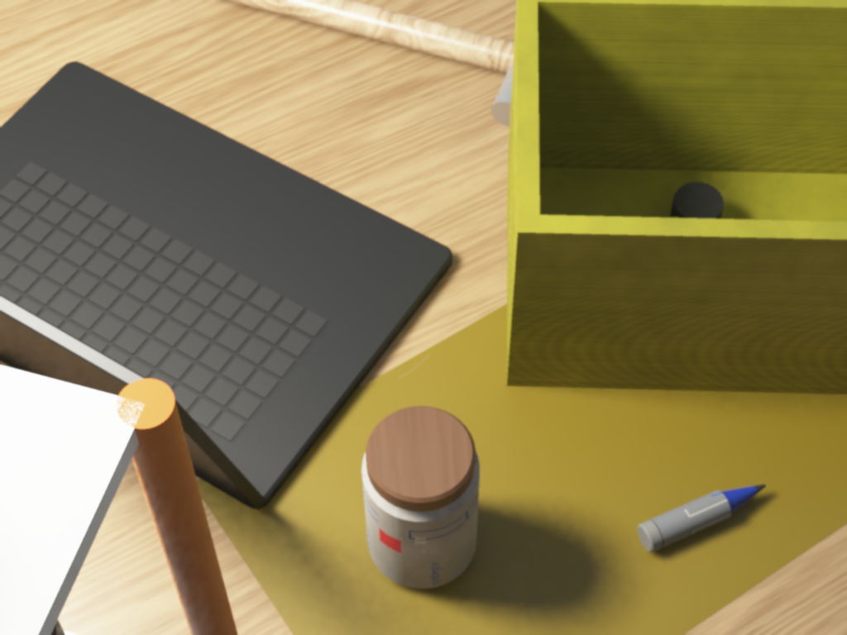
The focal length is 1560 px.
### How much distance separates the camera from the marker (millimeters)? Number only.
968

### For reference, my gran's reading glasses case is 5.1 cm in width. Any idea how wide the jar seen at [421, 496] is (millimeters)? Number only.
65

